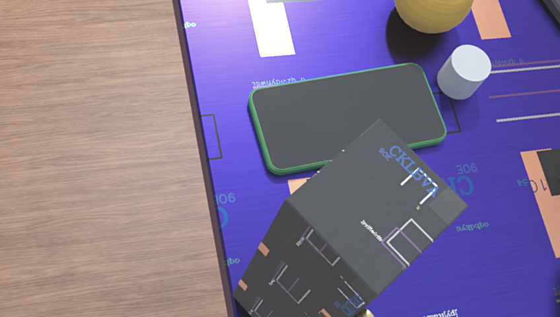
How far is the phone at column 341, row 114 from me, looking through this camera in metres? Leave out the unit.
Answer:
0.6
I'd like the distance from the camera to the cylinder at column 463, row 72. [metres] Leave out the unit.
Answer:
0.611
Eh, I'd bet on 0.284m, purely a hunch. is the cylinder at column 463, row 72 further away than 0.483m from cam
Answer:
yes
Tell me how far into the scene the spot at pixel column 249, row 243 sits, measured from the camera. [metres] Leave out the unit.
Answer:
0.553
